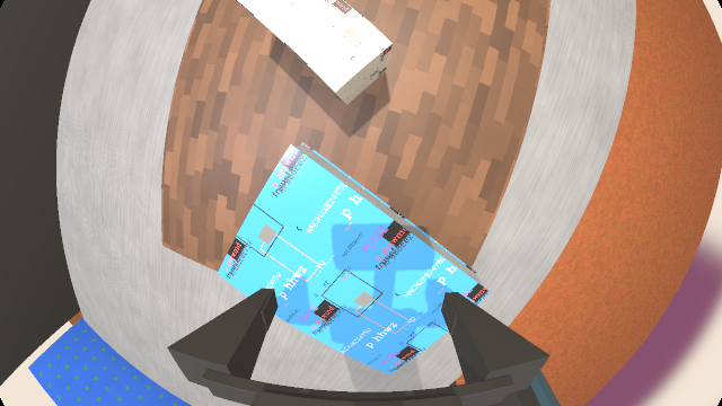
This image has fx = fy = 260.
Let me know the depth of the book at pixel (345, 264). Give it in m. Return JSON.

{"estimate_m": 0.196}

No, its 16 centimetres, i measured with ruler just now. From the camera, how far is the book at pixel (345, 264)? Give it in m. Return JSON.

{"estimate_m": 0.16}

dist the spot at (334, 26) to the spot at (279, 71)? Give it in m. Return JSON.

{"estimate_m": 0.074}

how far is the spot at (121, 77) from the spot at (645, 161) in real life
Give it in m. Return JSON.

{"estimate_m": 1.976}

